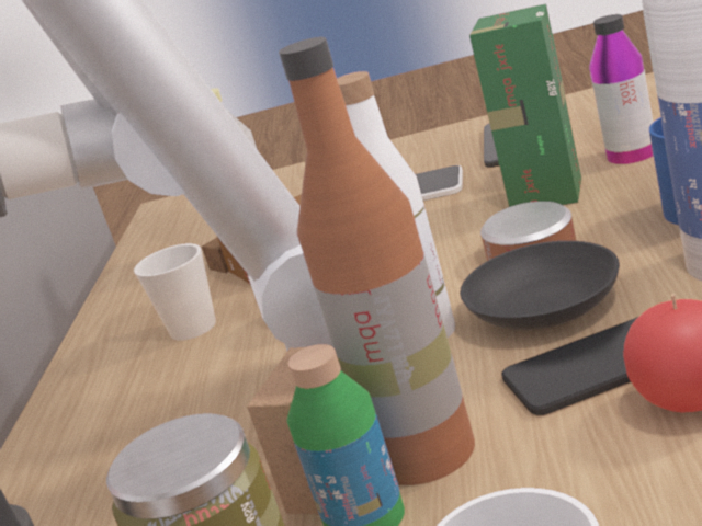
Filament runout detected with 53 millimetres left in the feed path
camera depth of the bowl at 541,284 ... 942 millimetres
